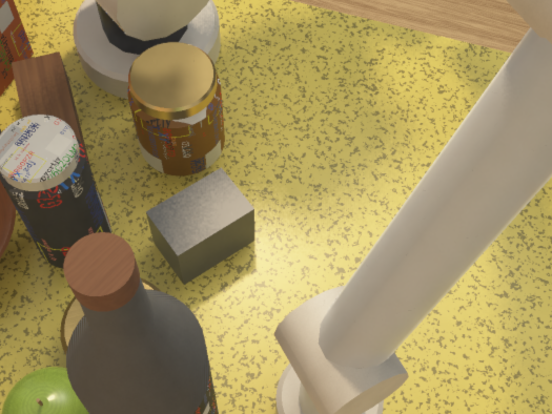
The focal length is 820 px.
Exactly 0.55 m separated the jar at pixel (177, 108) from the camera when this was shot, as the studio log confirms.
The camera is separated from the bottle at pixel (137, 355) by 0.35 m.
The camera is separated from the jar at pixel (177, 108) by 0.55 m.
